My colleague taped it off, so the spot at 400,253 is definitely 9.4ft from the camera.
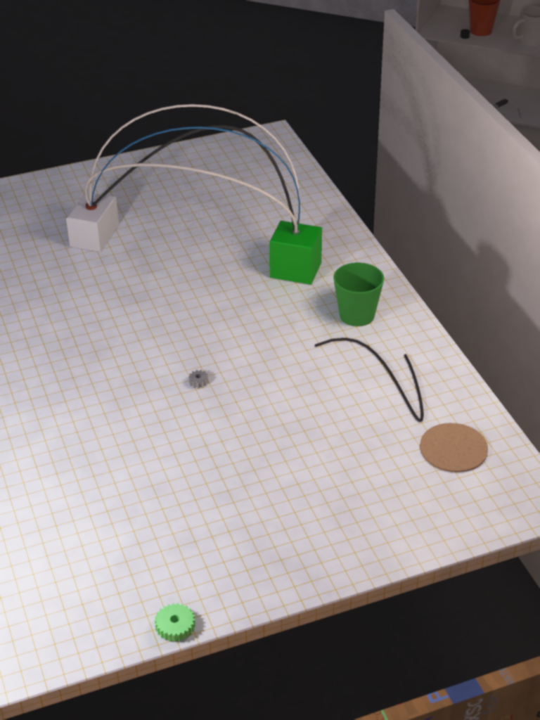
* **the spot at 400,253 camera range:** 9.4ft
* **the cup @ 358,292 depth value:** 6.9ft
